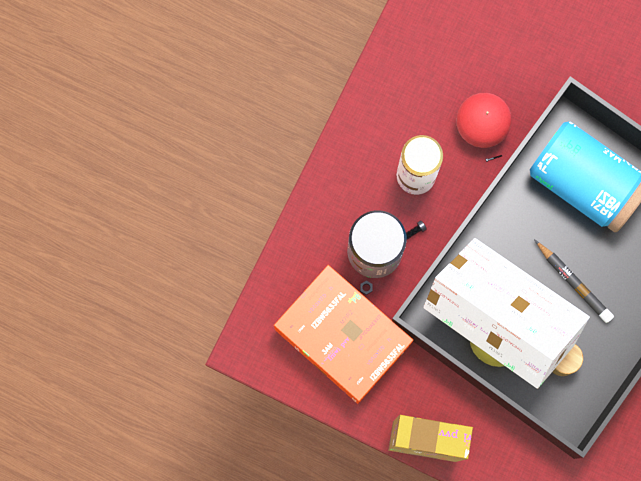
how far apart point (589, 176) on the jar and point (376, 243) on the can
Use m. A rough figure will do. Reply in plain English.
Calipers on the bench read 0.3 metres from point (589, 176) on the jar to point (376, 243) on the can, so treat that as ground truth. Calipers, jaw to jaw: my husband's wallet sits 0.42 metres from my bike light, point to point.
Straight-line distance, point (589, 176) on the jar to point (376, 243) on the can: 0.3 metres.
